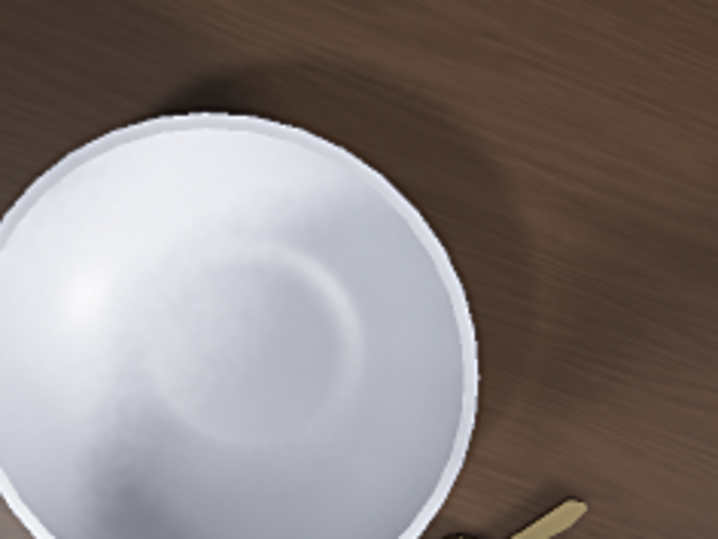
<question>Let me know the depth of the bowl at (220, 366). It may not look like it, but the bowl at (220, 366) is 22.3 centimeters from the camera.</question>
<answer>22.3 centimeters</answer>
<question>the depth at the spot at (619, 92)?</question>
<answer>around 21.7 centimeters</answer>
